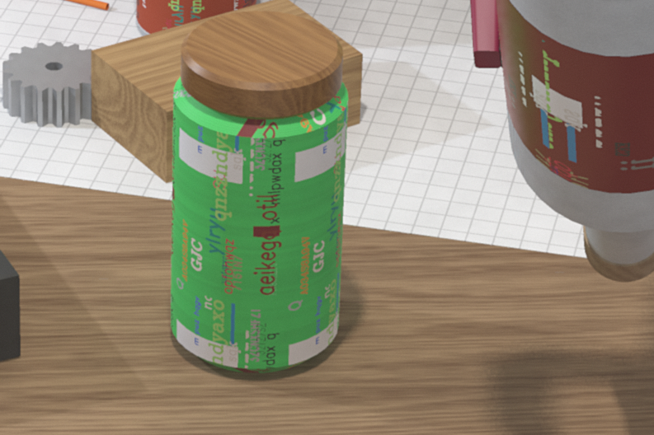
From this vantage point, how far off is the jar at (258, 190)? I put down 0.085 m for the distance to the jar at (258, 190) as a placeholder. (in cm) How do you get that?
True size ≈ 6.2 cm
Endpoints: (172, 190), (343, 193)
Size in pixels = √((343 − 172)² + (193 − 190)²) = 171 px
Focal length ≈ 3250 px
Depth = focal length × true size / size in pixels = 3250 × 6.2 / 171 = 117.8 cm
